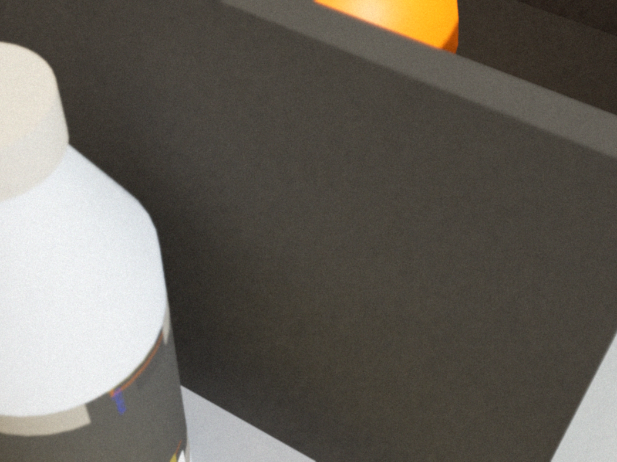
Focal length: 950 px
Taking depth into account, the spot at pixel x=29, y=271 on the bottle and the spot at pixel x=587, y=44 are 12.7 inches apart.
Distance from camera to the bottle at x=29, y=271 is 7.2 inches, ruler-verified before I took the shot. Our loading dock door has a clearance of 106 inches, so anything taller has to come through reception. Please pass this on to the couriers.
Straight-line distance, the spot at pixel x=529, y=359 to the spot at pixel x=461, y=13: 10.6 inches.
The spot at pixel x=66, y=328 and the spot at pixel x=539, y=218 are 3.7 inches apart.
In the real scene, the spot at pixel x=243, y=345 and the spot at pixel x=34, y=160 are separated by 4.7 inches, point to point.
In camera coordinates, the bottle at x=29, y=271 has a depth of 7.2 inches.
